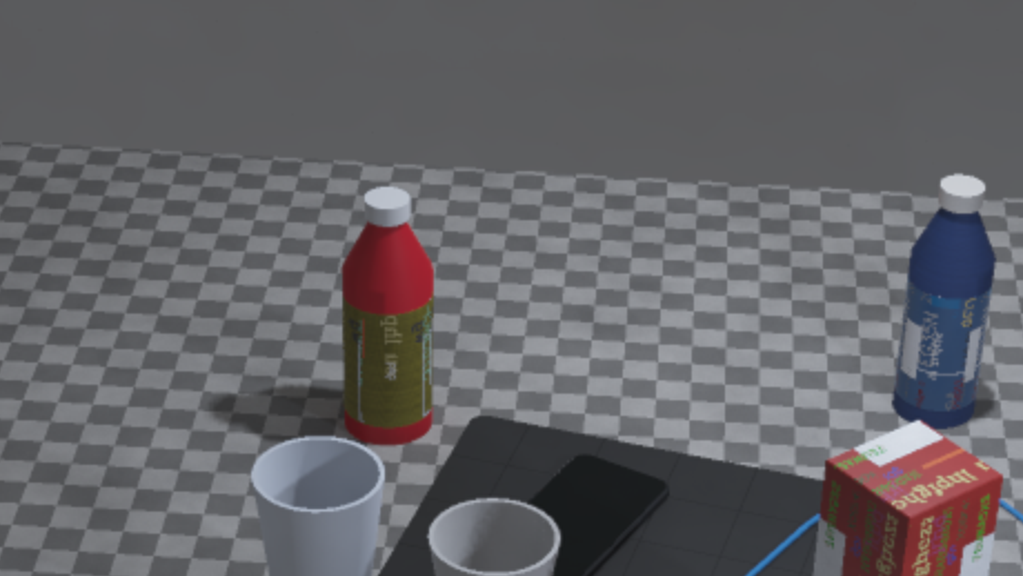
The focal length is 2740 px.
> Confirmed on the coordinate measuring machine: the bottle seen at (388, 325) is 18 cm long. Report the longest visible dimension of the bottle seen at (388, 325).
18 cm
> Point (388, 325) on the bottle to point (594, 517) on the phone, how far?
About 19 cm
